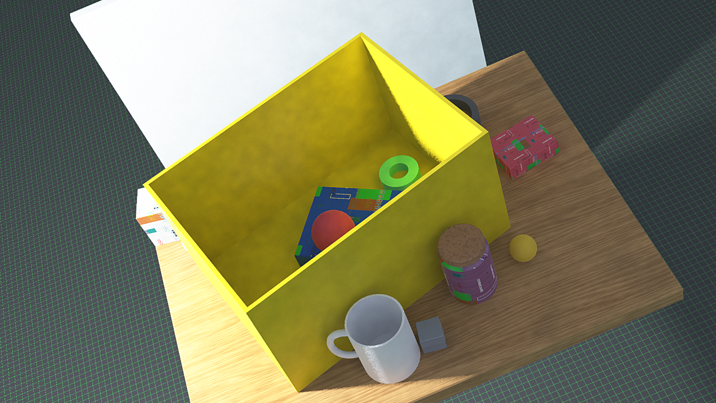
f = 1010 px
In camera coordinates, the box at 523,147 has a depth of 1.56 metres.
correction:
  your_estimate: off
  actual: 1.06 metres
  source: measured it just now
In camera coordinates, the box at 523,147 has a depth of 1.06 metres.
